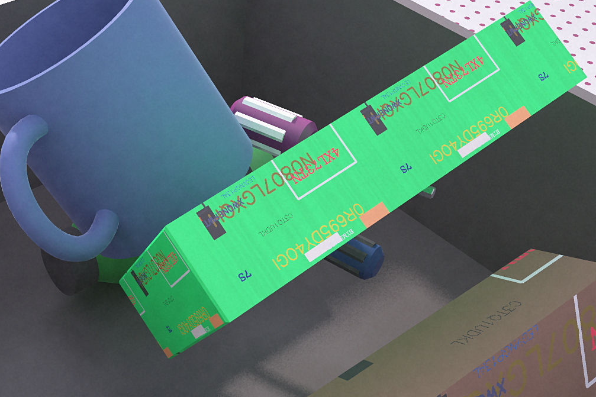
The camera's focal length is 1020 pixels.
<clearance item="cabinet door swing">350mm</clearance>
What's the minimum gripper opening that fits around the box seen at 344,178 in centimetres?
3.5
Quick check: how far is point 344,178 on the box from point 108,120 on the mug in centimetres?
10
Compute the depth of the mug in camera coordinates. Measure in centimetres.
38.8
